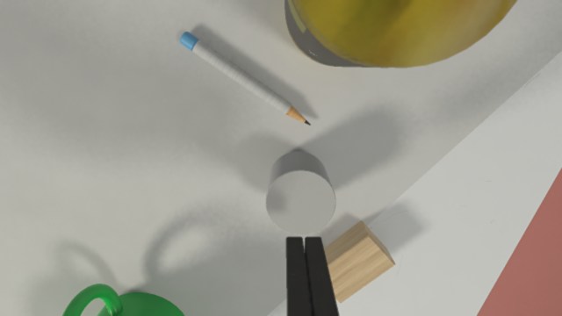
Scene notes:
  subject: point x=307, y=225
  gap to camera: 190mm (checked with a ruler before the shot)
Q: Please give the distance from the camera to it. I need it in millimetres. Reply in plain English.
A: From what you told me, 190mm.
